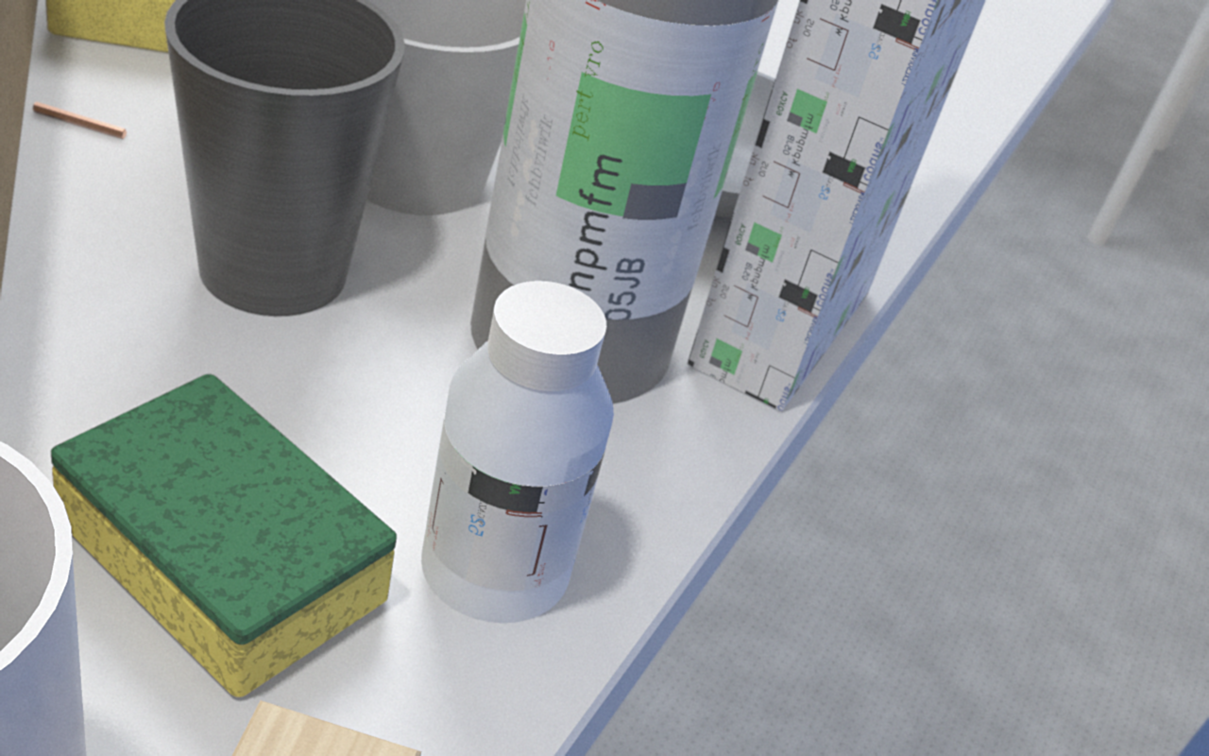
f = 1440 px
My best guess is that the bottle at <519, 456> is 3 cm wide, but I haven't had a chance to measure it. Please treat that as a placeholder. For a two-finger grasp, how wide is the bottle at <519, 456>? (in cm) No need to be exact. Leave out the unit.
5

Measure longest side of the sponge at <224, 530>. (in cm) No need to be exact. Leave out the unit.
9

